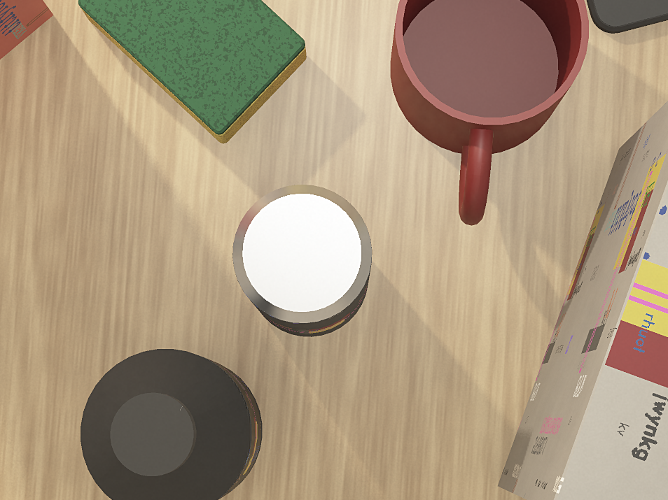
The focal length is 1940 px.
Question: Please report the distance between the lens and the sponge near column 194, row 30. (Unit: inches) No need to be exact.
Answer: 33 inches.

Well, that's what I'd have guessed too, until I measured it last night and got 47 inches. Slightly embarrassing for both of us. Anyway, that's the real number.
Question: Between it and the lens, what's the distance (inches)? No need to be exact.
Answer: 47 inches.

